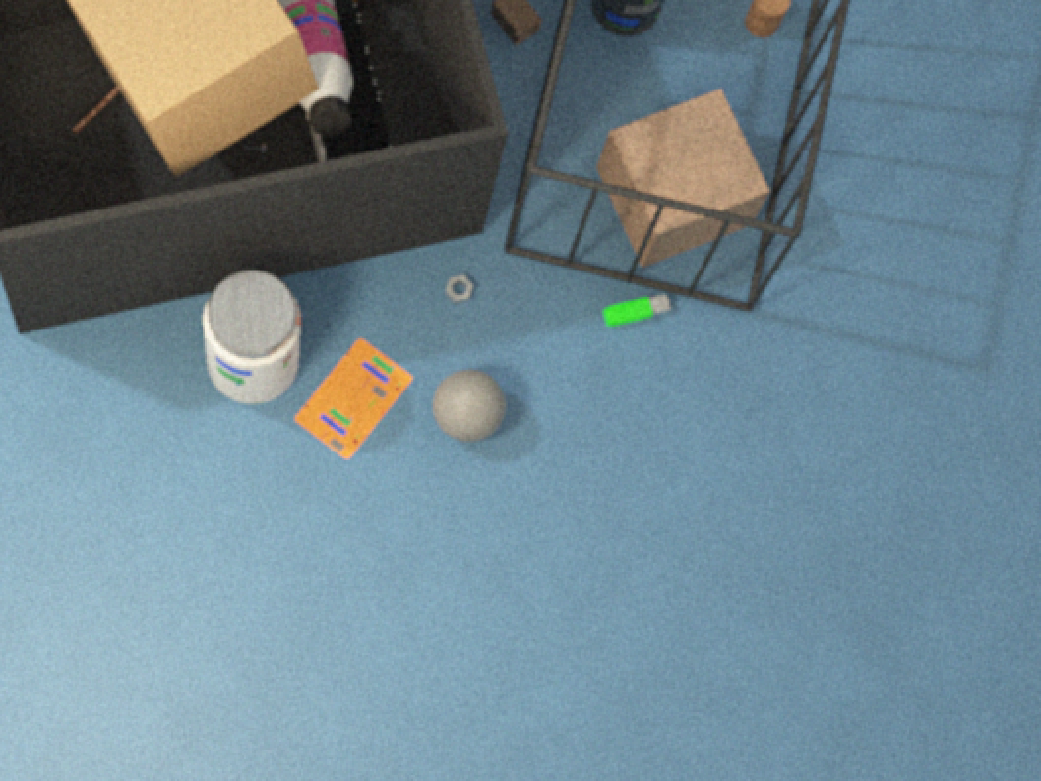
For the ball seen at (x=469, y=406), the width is 0.05 metres.
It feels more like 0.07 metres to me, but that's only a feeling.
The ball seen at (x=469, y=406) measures 0.05 metres across.
